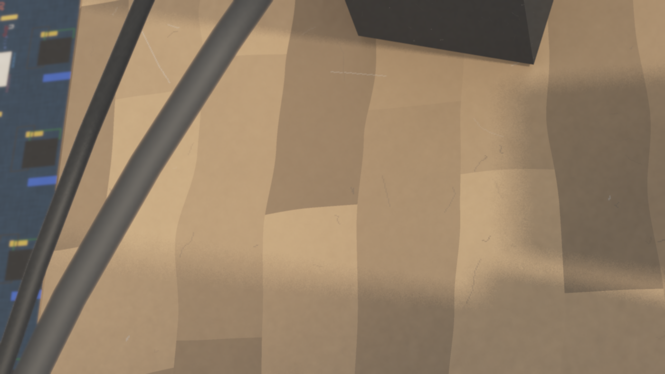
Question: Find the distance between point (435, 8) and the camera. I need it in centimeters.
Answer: 49.2 cm

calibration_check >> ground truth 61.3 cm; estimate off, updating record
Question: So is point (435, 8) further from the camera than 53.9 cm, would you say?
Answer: Yes

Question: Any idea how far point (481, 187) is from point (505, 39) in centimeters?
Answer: 7.7 cm

